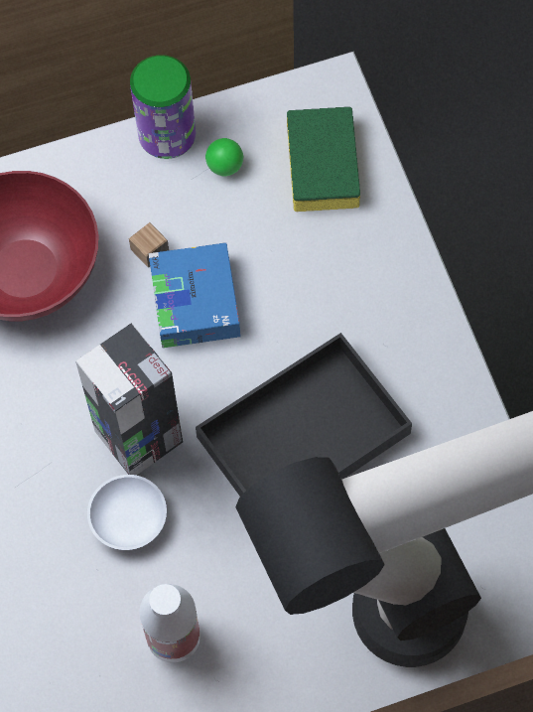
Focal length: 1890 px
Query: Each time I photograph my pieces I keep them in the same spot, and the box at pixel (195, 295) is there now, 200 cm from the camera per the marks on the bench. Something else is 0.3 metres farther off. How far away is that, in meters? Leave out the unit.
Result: 2.3
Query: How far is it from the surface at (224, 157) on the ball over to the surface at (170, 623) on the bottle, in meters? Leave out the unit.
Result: 0.55
